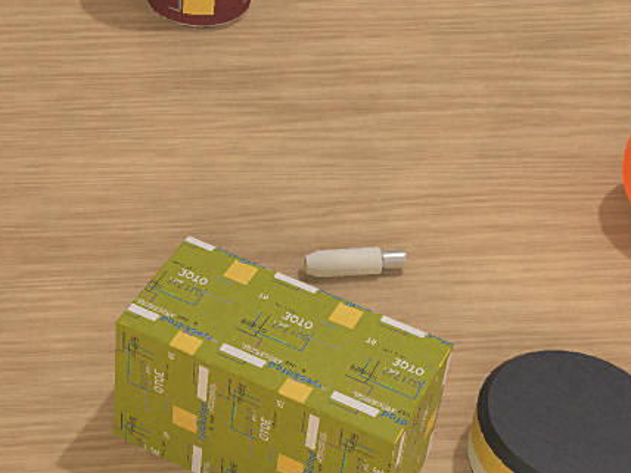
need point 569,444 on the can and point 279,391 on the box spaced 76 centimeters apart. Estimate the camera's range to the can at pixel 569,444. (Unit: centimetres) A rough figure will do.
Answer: Approx. 67 centimeters.
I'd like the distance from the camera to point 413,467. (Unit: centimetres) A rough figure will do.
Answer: Approx. 67 centimeters.
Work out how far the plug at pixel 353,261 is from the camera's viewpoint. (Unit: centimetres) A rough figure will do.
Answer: Approx. 77 centimeters.
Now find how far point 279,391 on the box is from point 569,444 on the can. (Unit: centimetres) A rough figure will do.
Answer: Approx. 13 centimeters.
